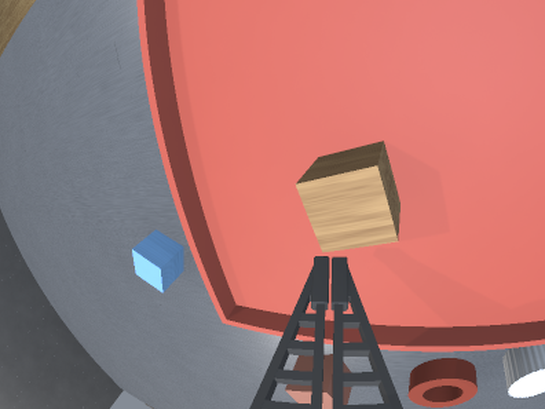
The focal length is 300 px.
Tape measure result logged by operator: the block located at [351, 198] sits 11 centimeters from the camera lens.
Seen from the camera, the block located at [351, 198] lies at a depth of 11 centimeters.
